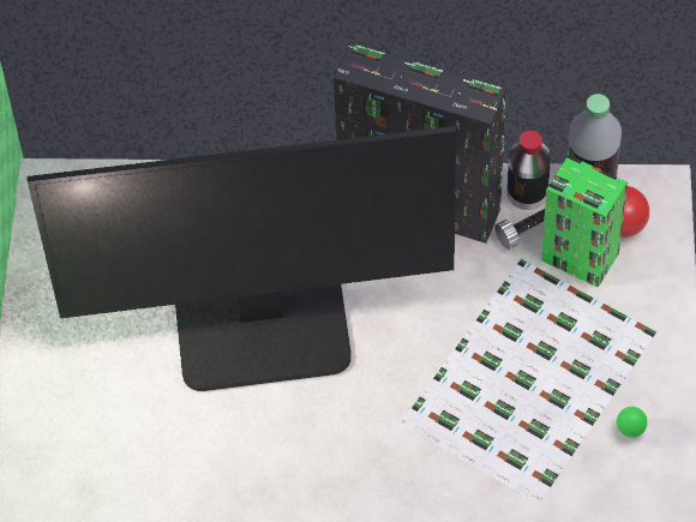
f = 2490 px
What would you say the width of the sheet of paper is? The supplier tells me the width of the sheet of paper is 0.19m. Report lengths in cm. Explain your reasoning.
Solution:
Real size = 19.0 cm (your figure)
Answer: 19.0 cm
